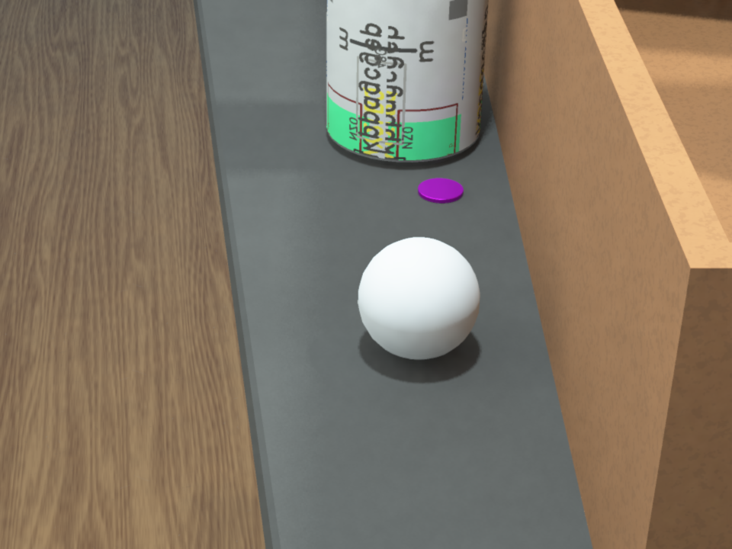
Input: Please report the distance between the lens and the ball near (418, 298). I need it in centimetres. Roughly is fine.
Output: 44cm
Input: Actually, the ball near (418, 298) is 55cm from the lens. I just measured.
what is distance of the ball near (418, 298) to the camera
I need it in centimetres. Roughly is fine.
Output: 55cm
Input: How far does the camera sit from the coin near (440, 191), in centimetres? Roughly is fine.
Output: 70cm
